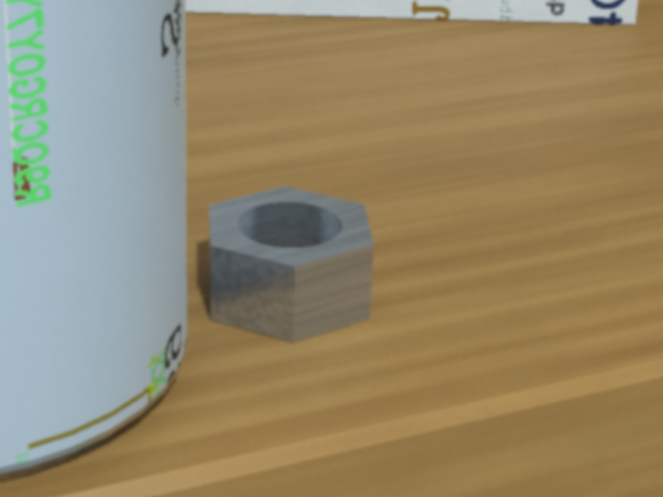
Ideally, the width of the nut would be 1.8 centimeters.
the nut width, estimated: 2.6 centimeters
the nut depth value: 25.4 centimeters
